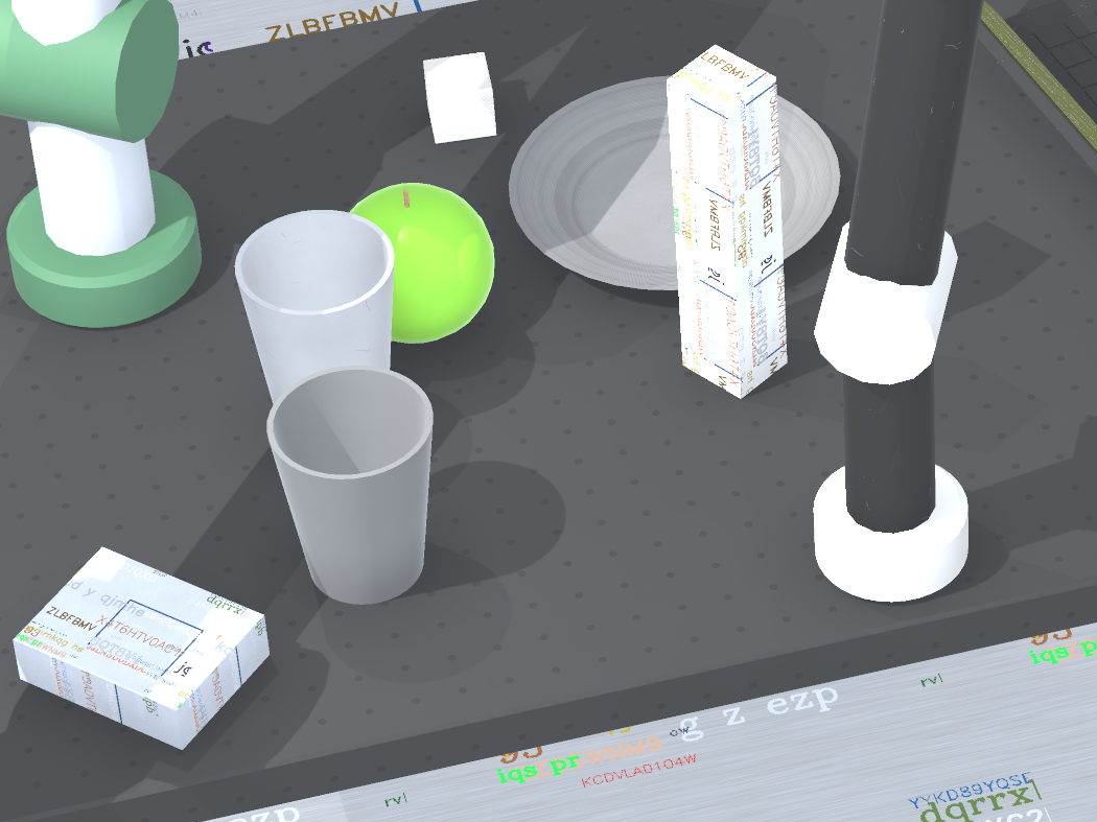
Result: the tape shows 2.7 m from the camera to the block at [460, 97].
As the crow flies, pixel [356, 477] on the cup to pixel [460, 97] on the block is 0.4 m.
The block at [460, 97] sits 2.7 m from the camera.
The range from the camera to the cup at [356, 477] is 2.4 m.
